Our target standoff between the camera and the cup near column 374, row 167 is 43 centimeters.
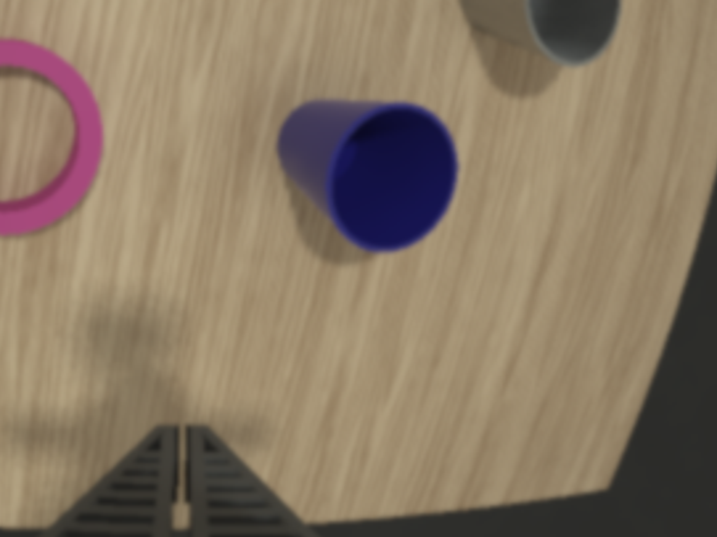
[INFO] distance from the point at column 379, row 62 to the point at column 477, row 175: 11.1 centimeters
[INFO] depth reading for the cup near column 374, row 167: 45.6 centimeters
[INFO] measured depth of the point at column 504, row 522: 203.8 centimeters
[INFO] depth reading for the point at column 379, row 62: 46.4 centimeters
